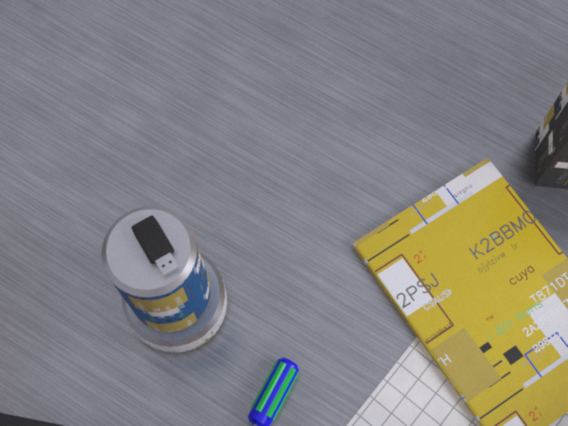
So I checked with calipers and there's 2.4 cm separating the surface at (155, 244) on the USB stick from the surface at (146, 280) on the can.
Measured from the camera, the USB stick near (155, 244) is 57.9 cm away.
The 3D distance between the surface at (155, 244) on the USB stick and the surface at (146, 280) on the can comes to 2.4 cm.
